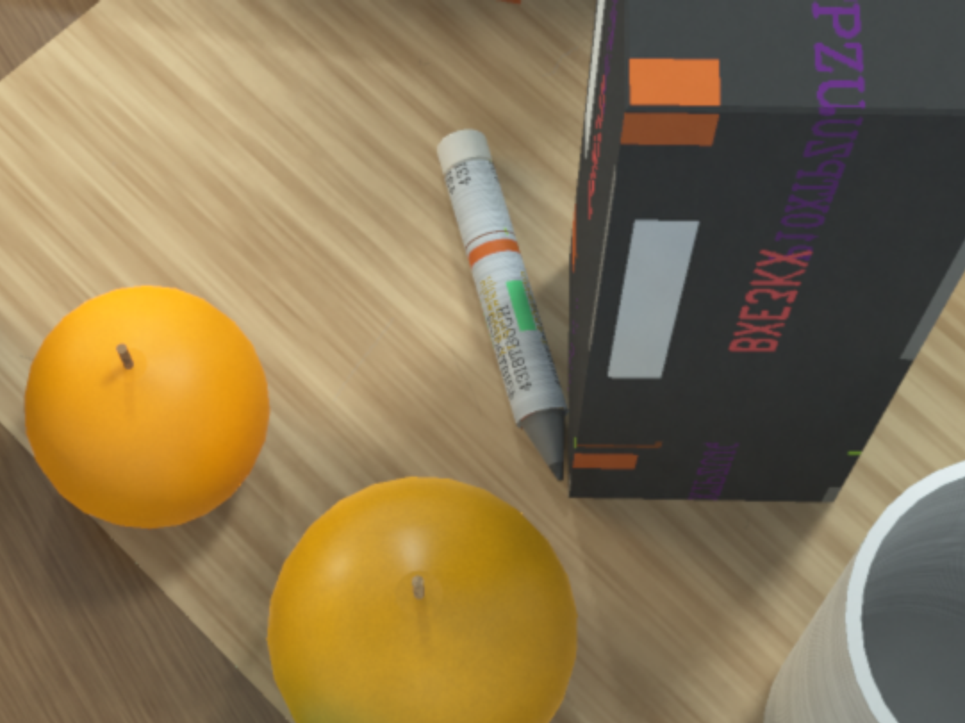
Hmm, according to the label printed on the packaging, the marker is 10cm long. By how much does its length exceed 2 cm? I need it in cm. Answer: 8 cm
